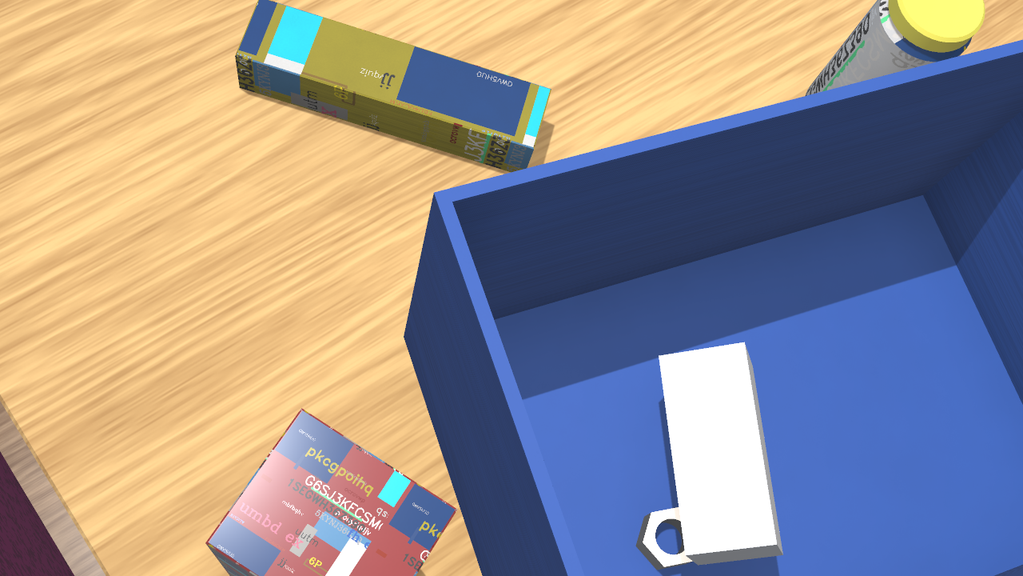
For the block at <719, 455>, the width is 0.051 meters.
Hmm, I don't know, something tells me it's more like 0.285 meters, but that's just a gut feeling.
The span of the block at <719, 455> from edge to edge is 0.051 meters.
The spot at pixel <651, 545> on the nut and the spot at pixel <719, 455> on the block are 0.076 meters apart.
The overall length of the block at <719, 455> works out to 0.119 meters.
